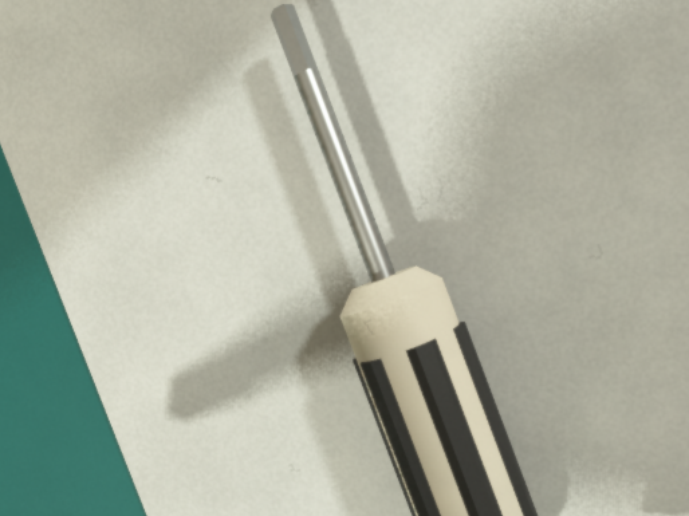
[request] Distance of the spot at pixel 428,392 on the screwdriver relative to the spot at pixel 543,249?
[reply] I get 3 cm.
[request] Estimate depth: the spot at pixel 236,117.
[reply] The spot at pixel 236,117 sits about 11.3 cm away.
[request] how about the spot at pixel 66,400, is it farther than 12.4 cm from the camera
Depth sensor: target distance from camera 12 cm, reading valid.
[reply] No.
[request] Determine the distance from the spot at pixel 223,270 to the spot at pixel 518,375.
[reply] 4.9 cm
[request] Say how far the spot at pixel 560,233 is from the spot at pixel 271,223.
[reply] Straight line: 4.4 cm.
